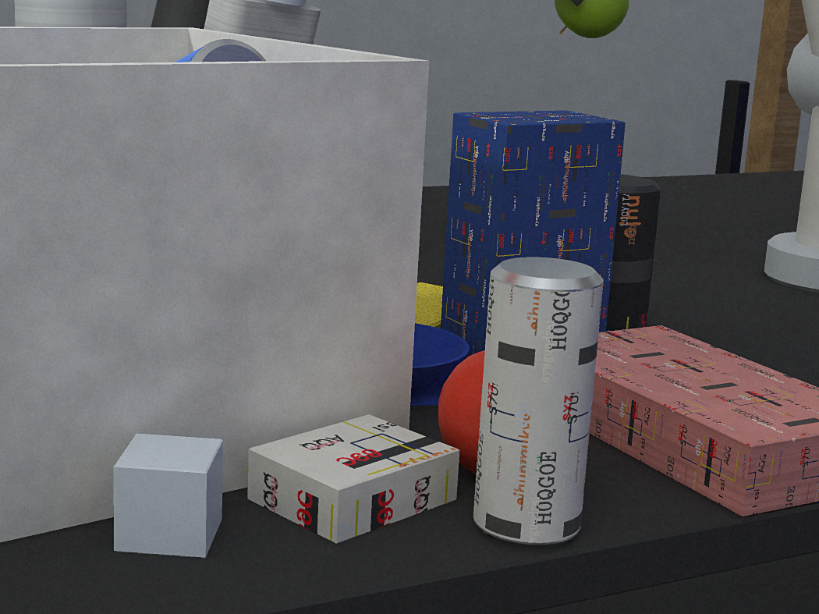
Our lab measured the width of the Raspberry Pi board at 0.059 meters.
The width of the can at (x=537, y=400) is 0.051 meters.
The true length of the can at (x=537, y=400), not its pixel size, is 0.139 meters.
